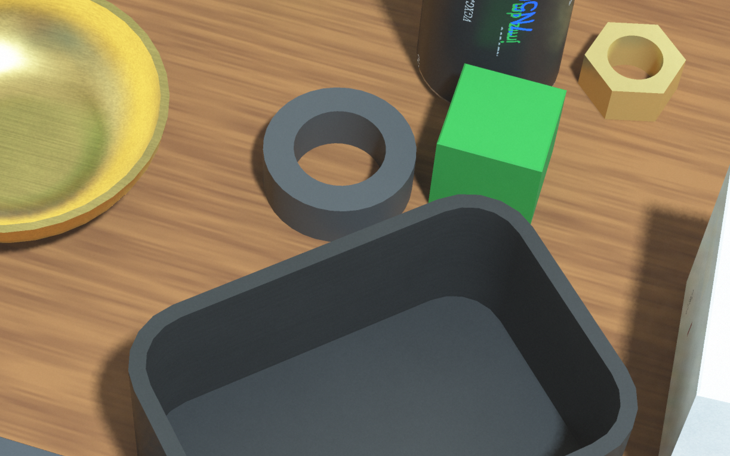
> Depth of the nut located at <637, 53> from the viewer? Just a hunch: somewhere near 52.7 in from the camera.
27.2 in from the camera.
